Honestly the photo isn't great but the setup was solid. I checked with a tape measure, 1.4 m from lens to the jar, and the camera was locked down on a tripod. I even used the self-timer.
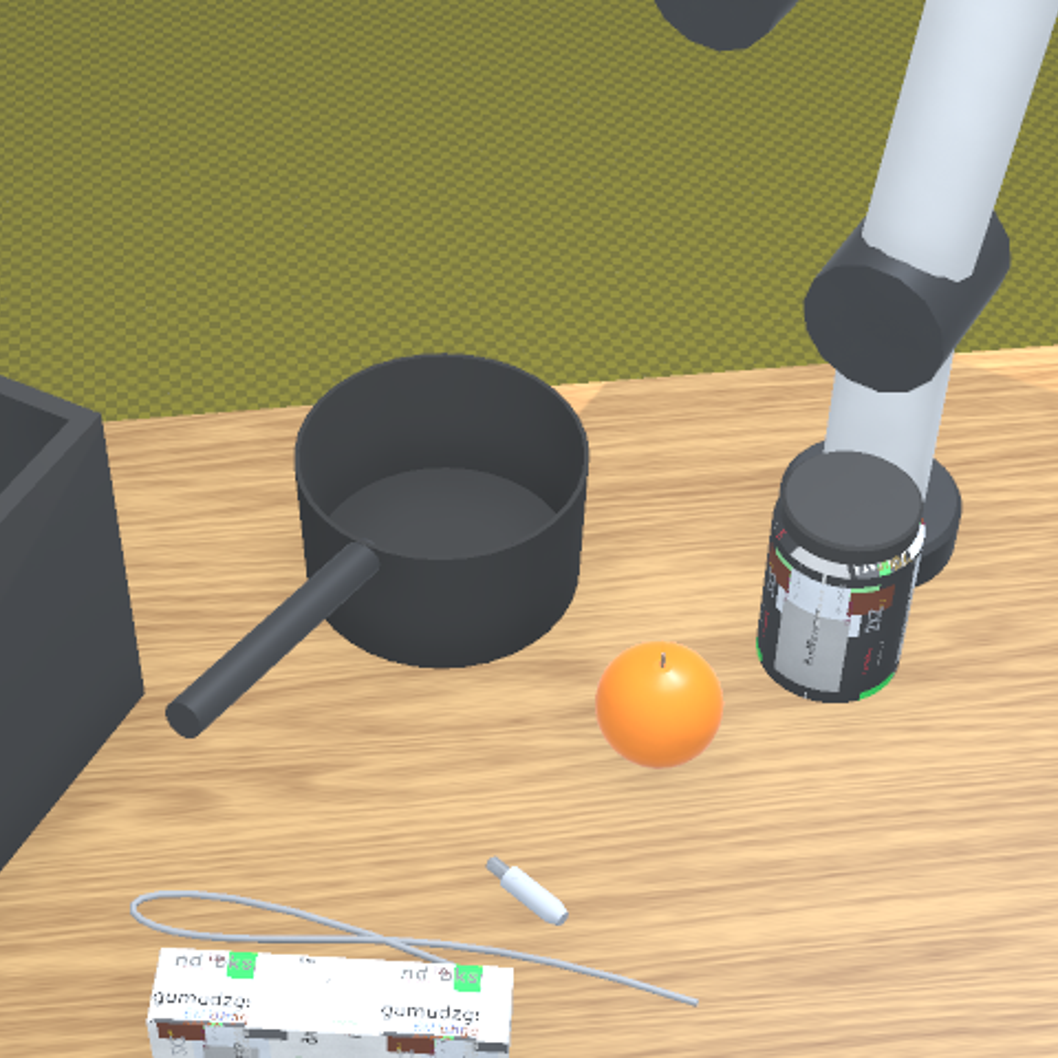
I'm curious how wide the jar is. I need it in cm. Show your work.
Distance from the camera = 140.0 cm (your figure)
Opposite edges: (767, 562), (910, 591)
Span in pixels = √((910 - 767)² + (591 - 562)²) = 146 px
Focal length ≈ 2350 px
True span = distance from the camera × span in pixels / focal length = 140.0 × 146 / 2350 = 8.7 cm
